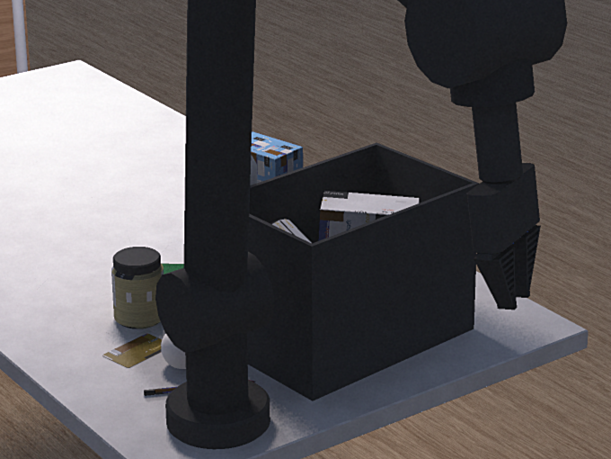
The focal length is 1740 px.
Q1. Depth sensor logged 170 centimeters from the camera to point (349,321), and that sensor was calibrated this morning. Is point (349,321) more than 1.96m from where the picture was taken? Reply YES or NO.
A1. NO.

